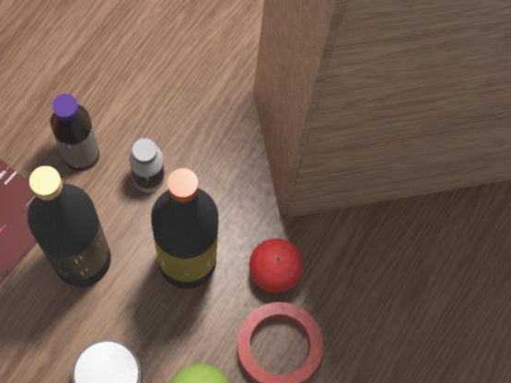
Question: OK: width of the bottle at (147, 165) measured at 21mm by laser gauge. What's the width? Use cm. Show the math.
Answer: Actual size ≈ 2.1 cm, as given
No estimate is needed, so the answer is 2.1 cm.
